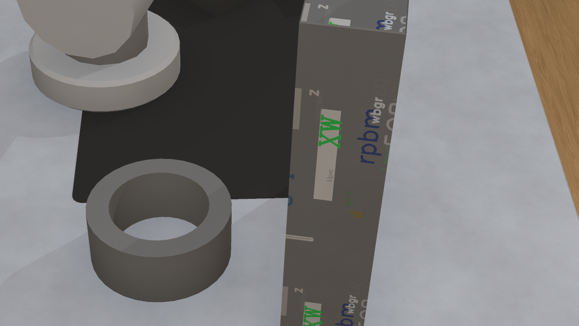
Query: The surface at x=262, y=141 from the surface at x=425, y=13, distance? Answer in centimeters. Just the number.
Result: 29.1
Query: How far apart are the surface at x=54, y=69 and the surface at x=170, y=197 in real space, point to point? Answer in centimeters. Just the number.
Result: 19.4
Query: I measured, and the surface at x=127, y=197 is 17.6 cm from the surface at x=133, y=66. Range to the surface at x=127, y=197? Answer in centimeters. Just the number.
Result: 76.8
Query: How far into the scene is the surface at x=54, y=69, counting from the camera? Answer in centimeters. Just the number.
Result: 88.9
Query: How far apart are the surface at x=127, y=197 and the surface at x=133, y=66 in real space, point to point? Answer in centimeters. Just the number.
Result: 17.6
